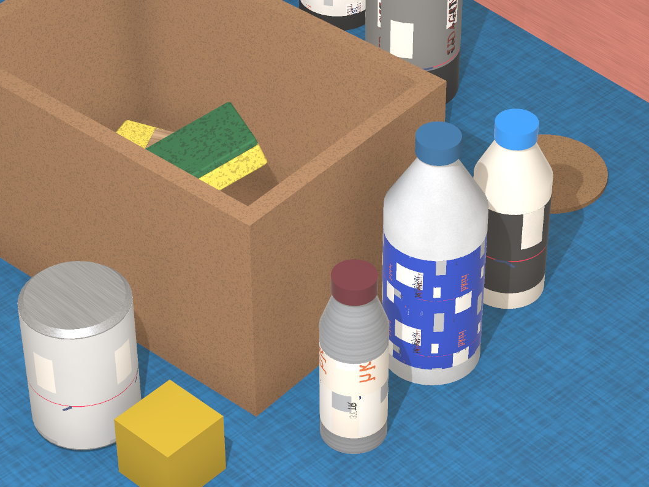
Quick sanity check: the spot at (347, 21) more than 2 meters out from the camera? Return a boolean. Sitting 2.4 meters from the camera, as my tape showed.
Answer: true
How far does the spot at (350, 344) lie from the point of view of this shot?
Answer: about 1.83 meters
